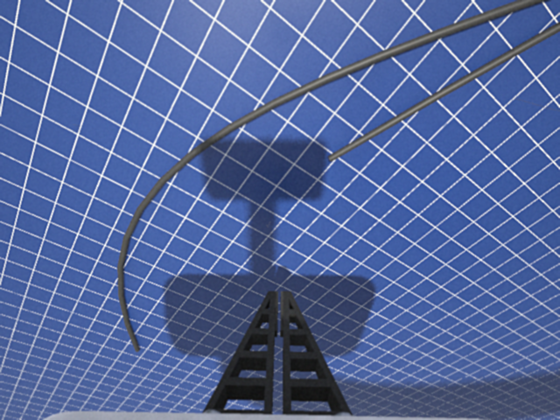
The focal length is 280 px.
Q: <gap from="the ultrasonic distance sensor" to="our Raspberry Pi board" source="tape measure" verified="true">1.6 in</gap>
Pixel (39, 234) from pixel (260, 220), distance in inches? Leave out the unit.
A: 4.8
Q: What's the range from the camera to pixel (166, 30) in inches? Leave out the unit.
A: 4.2
